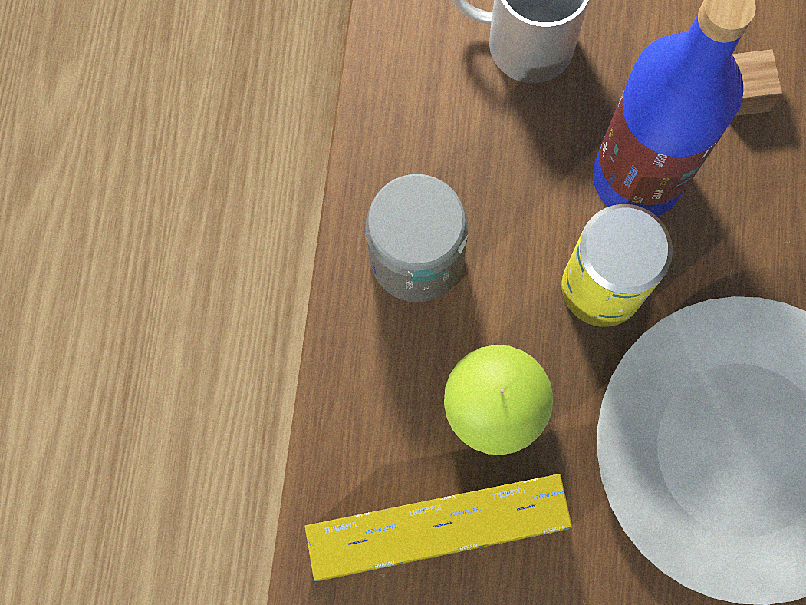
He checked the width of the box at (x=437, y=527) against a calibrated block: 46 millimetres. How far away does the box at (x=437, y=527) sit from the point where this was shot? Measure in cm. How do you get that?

True span ~ 4.6 cm (your figure)
Edges: (432, 500), (443, 554)
Apparent span = sqrt((443 - 432)**2 + (554 - 500)**2) = 55 px
Focal length ~ 1200 px
Distance = focal length * true span / apparent span = 1200 * 4.6 / 55 = 100.4 cm
